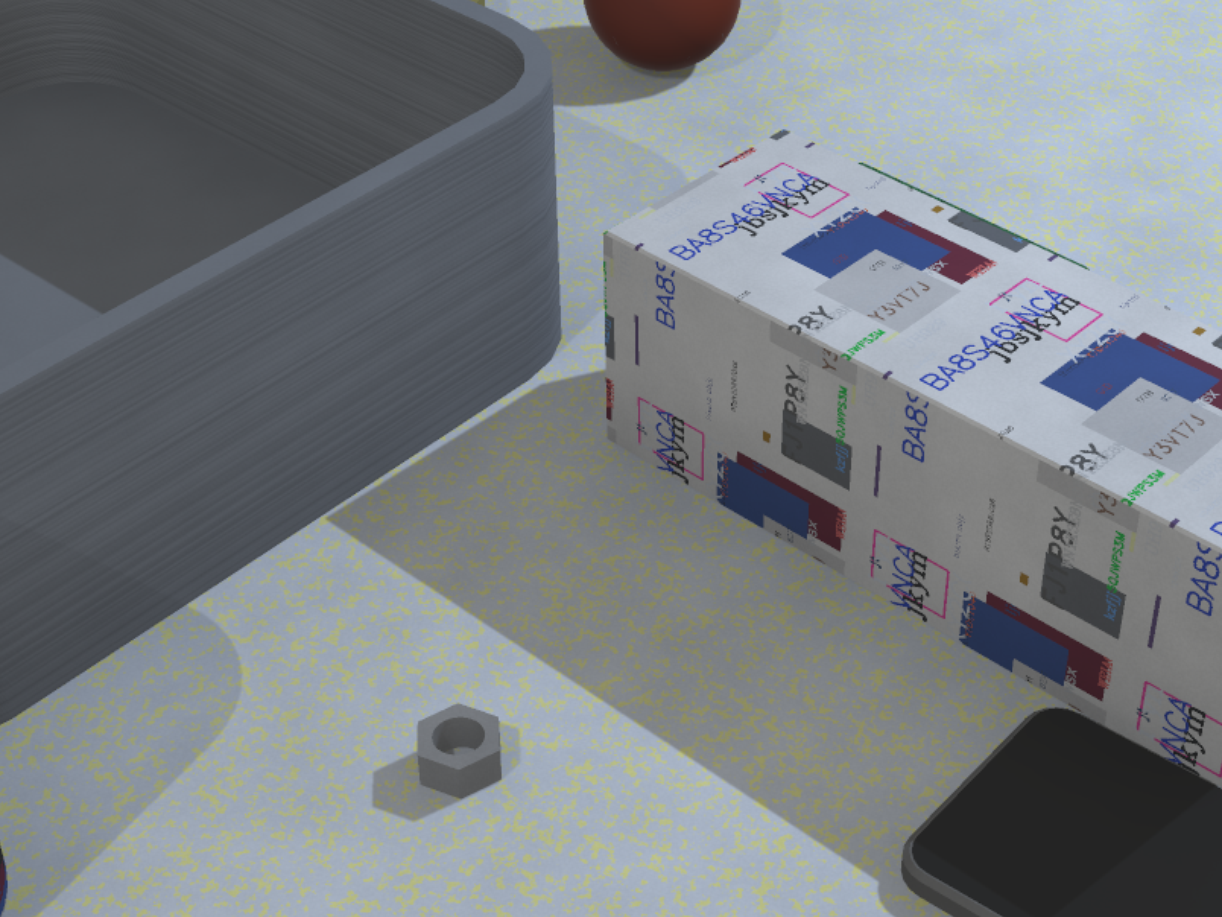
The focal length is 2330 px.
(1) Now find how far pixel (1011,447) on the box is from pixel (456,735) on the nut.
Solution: Estimated: 5.9 inches.
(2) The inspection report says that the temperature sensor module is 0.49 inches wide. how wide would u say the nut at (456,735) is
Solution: Around 0.7 inches across.
